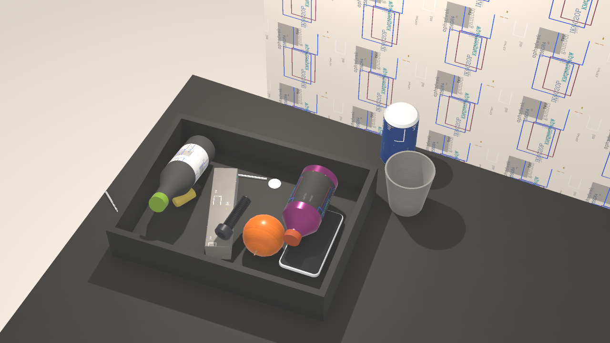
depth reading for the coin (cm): 188
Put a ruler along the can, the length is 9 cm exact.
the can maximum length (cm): 9
